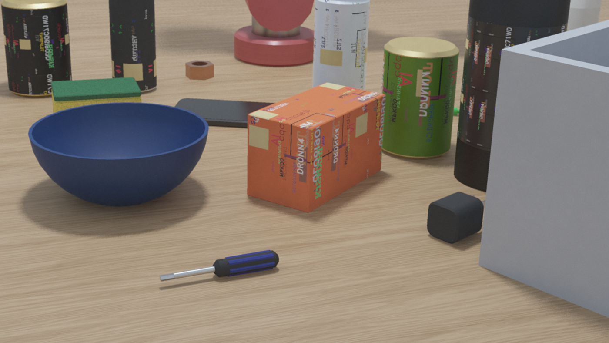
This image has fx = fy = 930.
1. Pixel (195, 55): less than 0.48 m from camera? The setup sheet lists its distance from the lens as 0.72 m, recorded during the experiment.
no
